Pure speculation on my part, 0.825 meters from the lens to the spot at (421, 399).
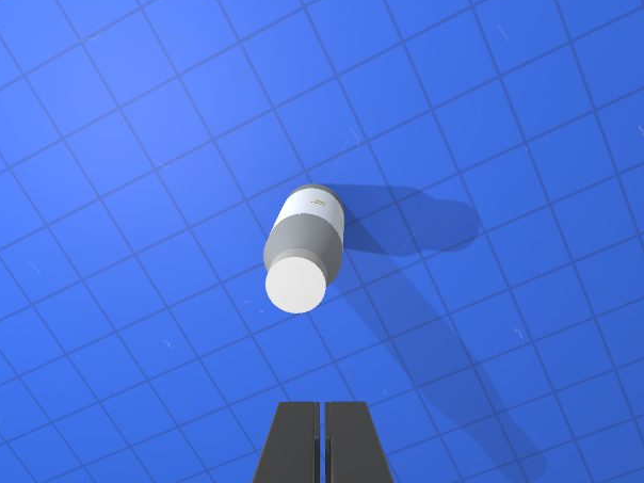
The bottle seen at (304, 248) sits 0.295 meters from the camera.
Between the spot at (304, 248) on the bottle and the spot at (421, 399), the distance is 0.22 meters.
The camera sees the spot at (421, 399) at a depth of 0.456 meters.
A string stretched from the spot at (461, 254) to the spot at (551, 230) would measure 0.065 meters.
